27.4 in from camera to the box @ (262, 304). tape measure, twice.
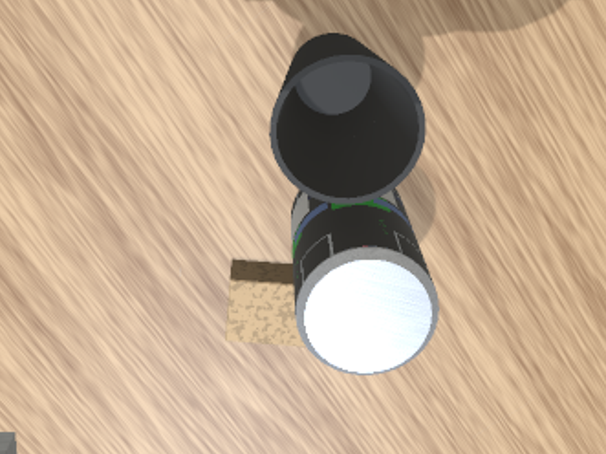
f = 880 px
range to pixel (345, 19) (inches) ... 25.5
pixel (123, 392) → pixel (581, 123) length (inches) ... 17.5
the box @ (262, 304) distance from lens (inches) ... 27.4
